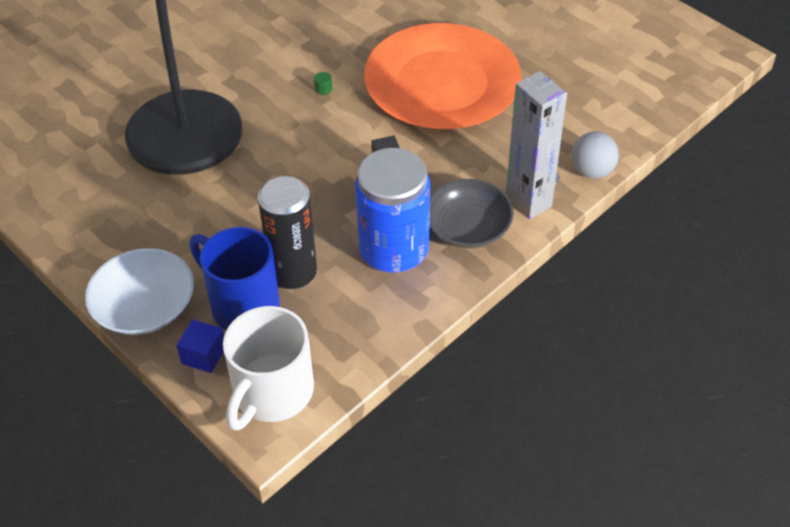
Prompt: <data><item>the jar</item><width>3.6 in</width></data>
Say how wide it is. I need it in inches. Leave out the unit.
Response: 3.6

